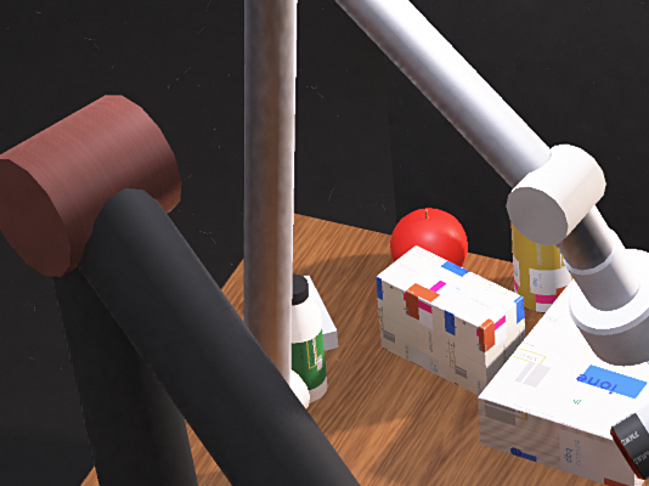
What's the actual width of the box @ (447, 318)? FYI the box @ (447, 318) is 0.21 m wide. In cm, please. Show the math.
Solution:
Physical span ≈ 21.0 cm (as stated)
So the width is 21.0 cm.
